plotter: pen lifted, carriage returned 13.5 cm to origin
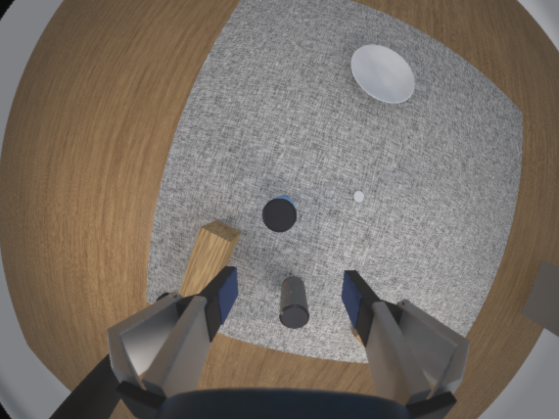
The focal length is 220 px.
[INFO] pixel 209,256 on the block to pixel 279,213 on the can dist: 16.2 cm.
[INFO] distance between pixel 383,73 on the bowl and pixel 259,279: 57.7 cm.
